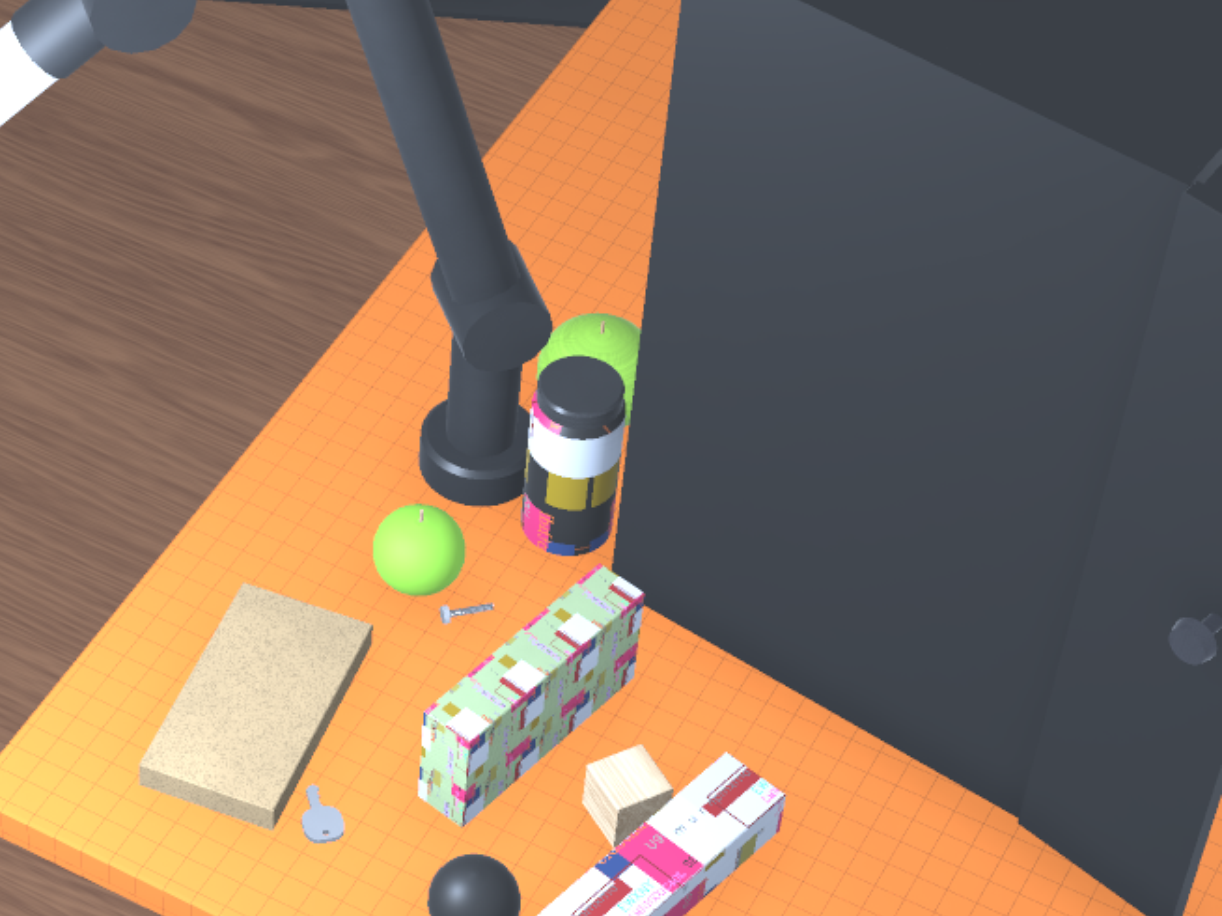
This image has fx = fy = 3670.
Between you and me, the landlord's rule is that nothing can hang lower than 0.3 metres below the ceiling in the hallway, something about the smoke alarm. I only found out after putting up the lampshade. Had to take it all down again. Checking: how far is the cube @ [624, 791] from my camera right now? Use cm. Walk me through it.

True size: about 5.2 cm
Endpoints: (590, 814), (657, 767)
Apparent size = sqrt((657 - 590)^2 + (814 - 767)^2) = 82 px
Depth = focal length * true size / apparent size = 3670 * 5.2 / 82 = 232.7 cm
